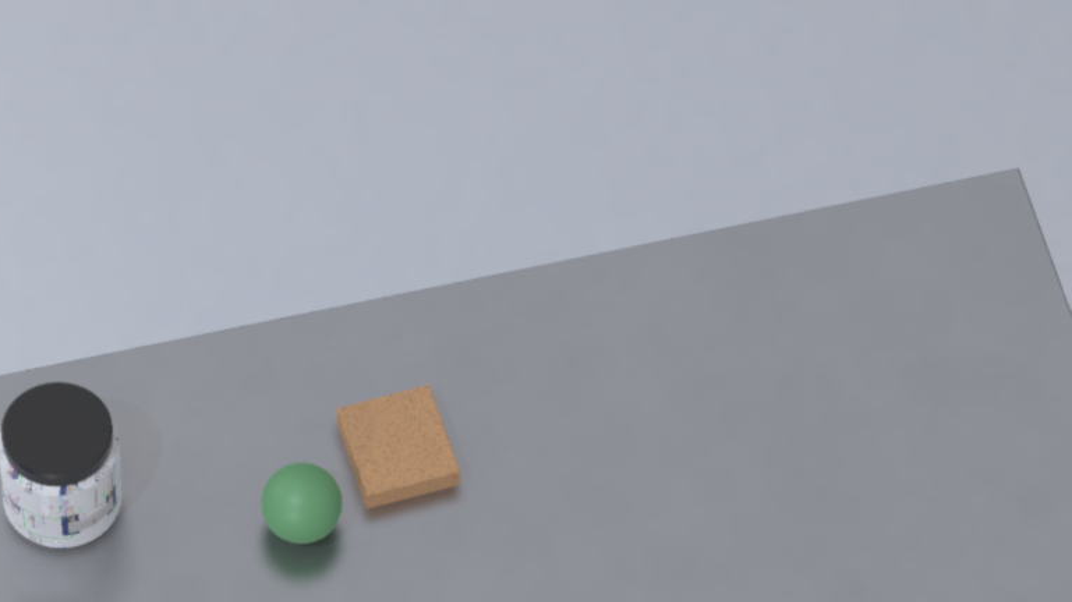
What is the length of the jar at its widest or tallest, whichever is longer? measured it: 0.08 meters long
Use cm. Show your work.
Actual size = 8.0 cm (your figure)
Answer: 8.0 cm
